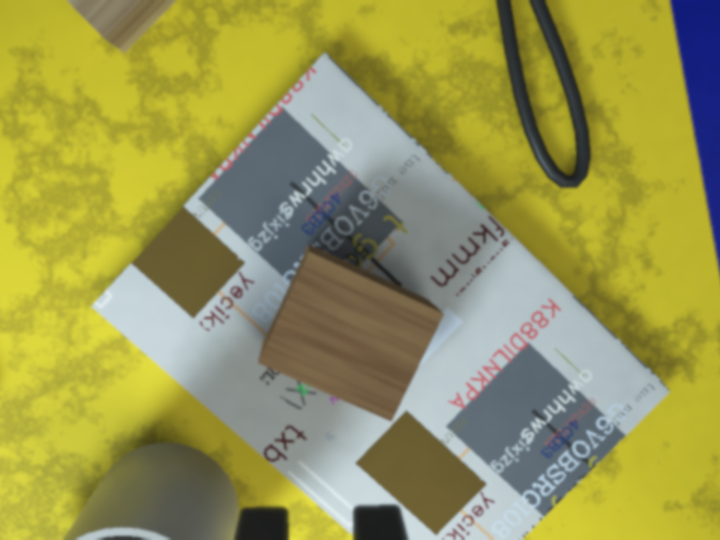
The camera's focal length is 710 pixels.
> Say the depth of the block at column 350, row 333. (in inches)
11.7
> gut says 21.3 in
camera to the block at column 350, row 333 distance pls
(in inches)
11.7
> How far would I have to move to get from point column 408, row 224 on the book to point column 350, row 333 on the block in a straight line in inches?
2.5
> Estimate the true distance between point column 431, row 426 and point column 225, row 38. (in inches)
8.2
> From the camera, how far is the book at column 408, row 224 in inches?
13
